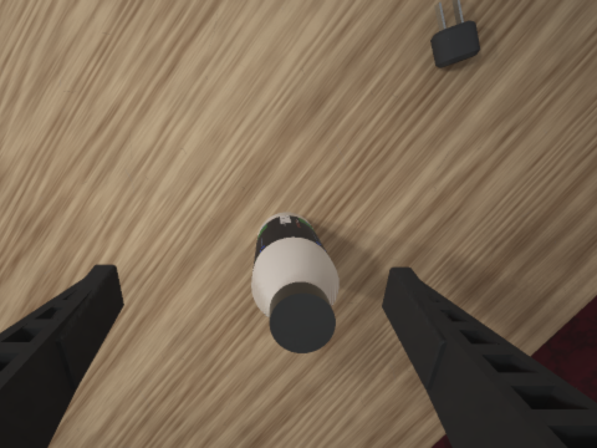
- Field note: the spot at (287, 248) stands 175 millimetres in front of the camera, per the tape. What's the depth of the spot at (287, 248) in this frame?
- 175 millimetres.
